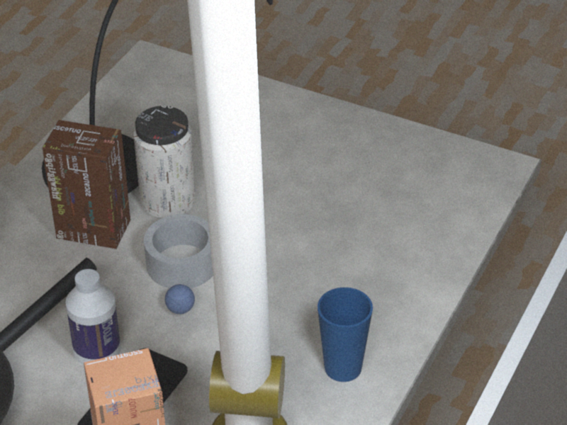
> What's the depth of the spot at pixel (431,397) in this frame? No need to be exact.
roughly 2.9 m
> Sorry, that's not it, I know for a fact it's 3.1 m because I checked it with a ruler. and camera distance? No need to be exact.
3.1 m
